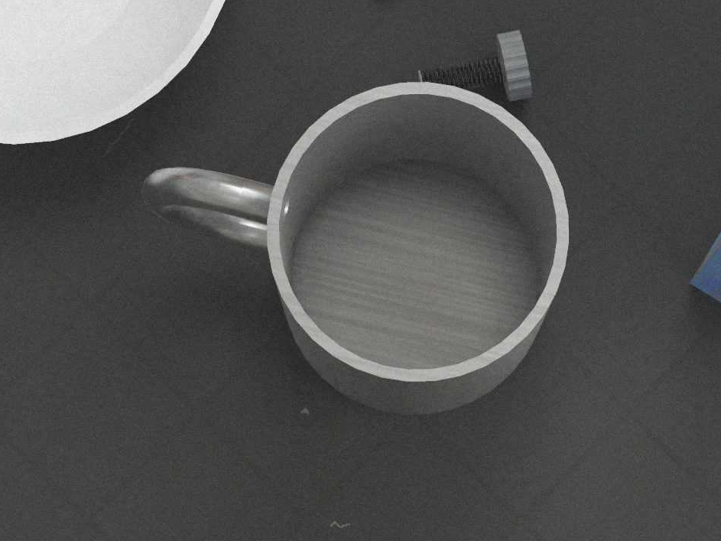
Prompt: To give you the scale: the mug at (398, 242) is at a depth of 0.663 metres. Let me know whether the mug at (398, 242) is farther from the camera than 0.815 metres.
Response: No

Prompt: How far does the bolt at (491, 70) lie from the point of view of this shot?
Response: Approx. 0.661 metres

